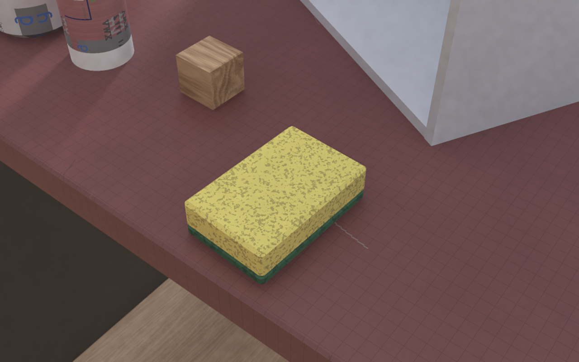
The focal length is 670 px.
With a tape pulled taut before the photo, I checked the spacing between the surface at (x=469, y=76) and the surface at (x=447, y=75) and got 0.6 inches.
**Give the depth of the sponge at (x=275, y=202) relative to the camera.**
12.2 inches

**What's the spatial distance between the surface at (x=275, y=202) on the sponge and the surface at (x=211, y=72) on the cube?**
4.1 inches

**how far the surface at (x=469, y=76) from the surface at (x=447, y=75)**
0.6 inches

